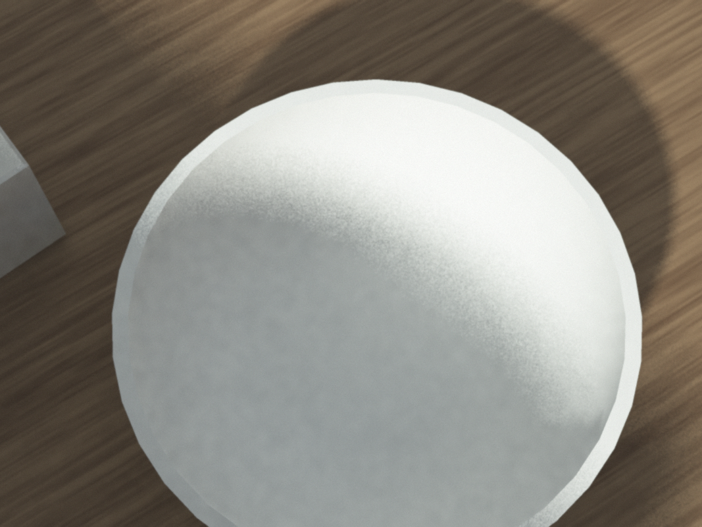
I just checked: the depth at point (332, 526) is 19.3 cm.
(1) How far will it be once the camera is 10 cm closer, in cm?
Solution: Going by the figure you gave, it's 9.3 cm.
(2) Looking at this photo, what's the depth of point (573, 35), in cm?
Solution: That's 23.1 cm.
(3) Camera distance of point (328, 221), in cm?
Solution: It's 21.3 cm away.
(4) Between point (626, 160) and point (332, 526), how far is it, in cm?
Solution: I get 7.9 cm.
